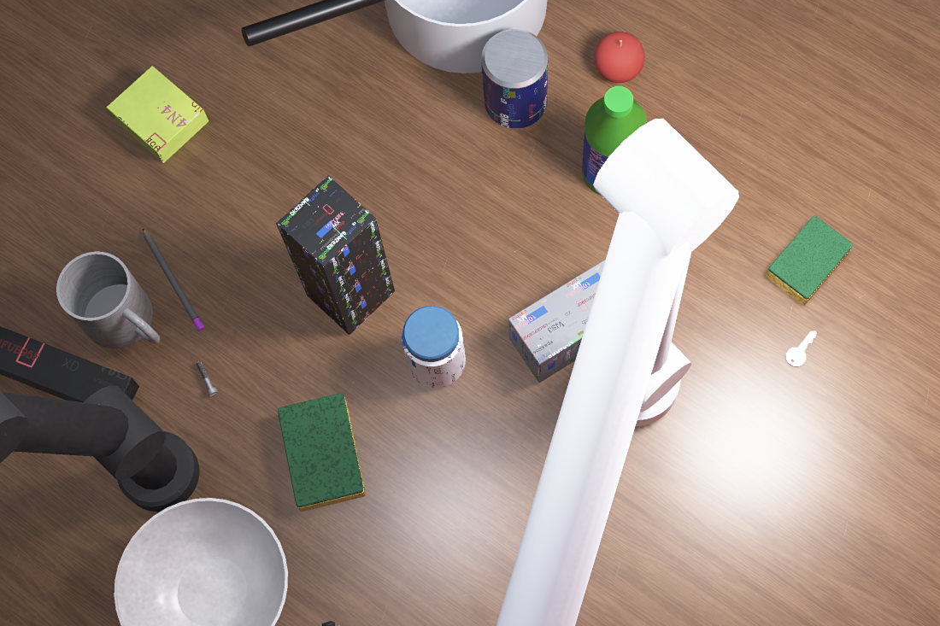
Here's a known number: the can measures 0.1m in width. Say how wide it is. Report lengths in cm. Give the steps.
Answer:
Real size = 10.0 cm, as given
There's nothing to calculate: the width is 10.0 cm.
